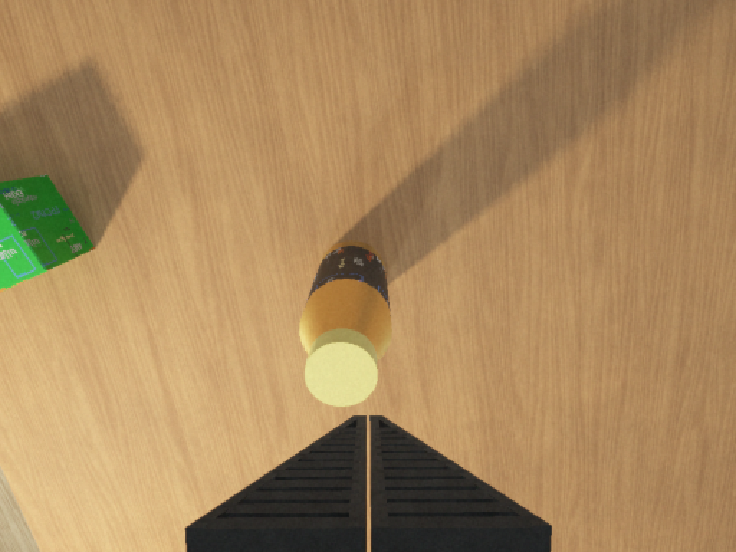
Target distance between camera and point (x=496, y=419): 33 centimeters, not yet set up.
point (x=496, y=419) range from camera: 35 centimeters.
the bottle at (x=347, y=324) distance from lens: 20 centimeters.
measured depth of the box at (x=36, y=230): 27 centimeters.
